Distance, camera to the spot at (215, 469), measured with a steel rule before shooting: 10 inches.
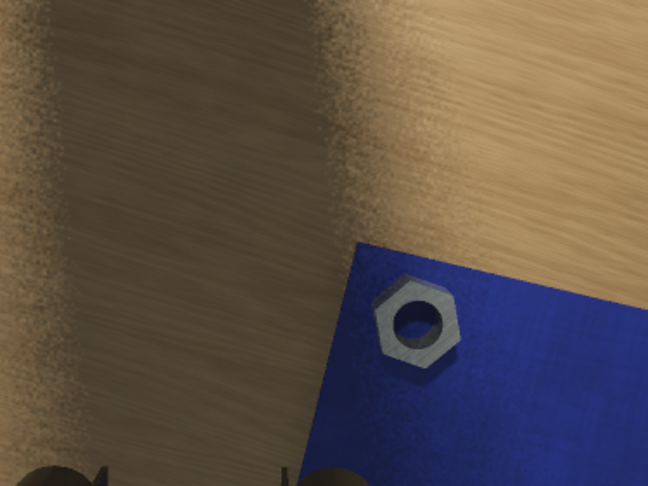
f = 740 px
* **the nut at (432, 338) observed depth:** 9 inches
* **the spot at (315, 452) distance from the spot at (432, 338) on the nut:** 2 inches
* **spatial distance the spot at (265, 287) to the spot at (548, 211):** 4 inches
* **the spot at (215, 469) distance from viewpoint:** 10 inches
